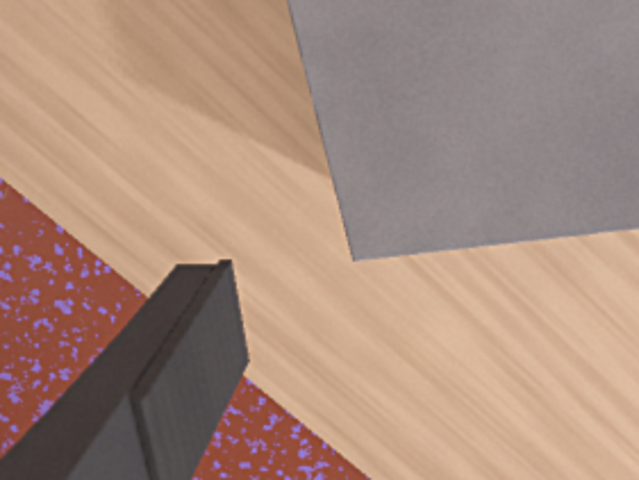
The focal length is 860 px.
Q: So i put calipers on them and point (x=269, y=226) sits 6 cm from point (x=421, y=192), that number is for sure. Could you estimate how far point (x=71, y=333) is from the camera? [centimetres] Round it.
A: about 27 cm
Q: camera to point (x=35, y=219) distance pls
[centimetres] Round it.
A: about 25 cm
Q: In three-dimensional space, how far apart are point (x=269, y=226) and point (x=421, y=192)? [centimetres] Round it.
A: 6 cm
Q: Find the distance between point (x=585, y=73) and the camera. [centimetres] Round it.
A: about 16 cm
